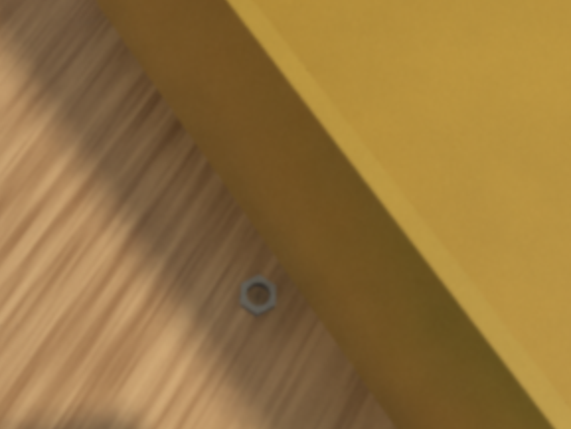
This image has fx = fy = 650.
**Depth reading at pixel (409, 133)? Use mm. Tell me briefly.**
About 201 millimetres.

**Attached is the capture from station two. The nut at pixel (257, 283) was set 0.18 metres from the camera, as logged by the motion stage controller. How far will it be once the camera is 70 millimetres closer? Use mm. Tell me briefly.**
It works out to 110 millimetres.

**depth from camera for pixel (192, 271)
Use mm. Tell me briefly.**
The depth is 183 millimetres.

